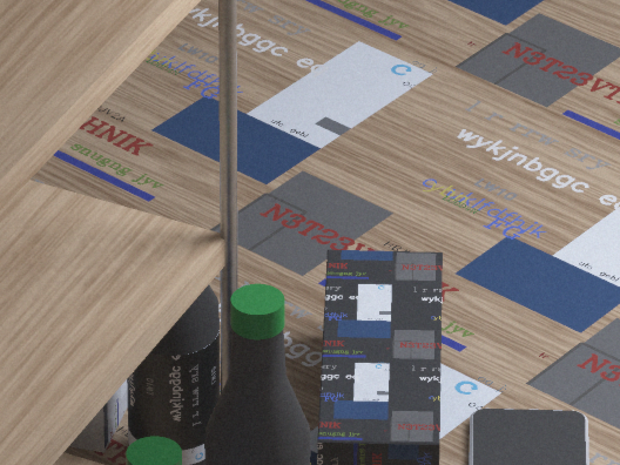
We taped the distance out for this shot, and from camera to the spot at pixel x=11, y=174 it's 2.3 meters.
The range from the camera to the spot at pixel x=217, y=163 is 3 meters.
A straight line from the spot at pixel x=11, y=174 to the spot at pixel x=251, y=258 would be 0.7 meters long.
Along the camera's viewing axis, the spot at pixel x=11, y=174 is 2.3 meters out.
